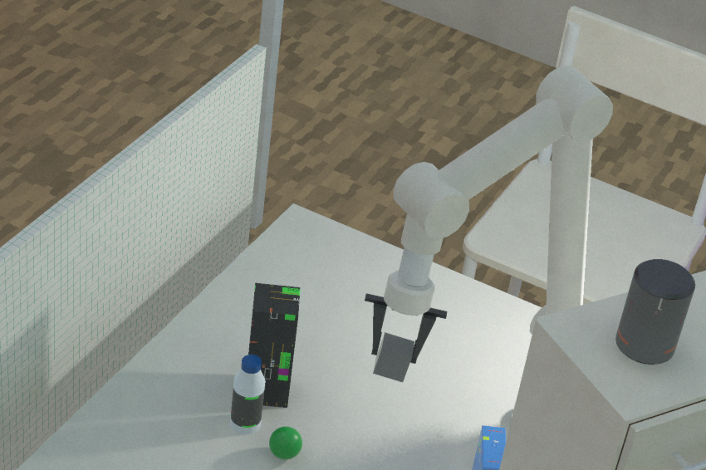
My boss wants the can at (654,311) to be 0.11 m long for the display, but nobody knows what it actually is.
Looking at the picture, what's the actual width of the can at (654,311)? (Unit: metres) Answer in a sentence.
Measured across, the can at (654,311) comes to 0.07 m.
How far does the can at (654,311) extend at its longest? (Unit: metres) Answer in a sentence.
The span of the can at (654,311) along its longest direction is 0.13 m.
